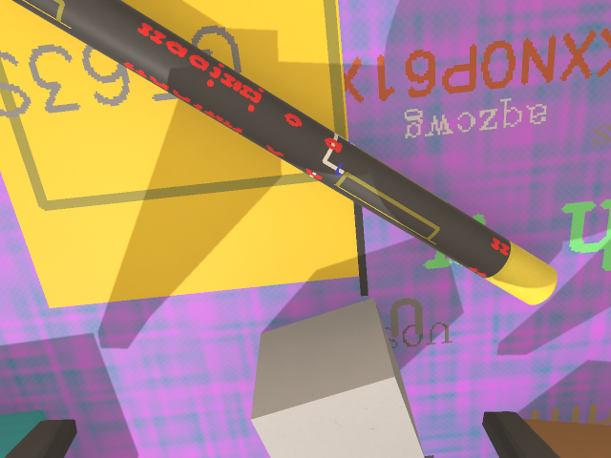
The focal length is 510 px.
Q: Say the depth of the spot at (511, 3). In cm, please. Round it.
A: 10 cm
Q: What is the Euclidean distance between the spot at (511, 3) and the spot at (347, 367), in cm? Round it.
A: 8 cm
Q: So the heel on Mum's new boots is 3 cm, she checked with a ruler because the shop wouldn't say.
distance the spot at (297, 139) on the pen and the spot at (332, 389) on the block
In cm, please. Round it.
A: 5 cm
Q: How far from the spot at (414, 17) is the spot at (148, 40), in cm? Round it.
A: 5 cm
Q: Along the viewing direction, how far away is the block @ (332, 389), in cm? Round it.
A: 10 cm
